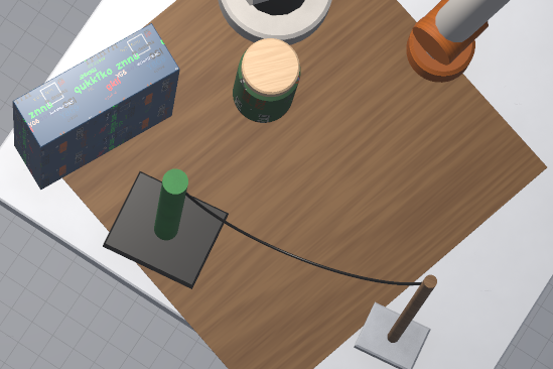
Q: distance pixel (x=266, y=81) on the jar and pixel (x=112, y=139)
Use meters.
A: 0.18m
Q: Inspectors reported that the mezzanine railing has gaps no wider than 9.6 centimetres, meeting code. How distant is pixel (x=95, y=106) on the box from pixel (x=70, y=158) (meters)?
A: 0.13m
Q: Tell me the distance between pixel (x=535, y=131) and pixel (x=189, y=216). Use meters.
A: 0.4m
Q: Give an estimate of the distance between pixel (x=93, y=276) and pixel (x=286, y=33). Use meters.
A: 0.93m
